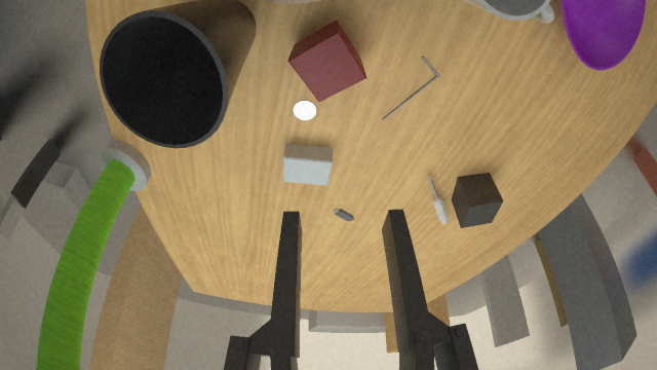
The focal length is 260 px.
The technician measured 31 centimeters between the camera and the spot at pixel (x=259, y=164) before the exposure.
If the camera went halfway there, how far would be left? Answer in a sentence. It works out to 15.5 centimeters.
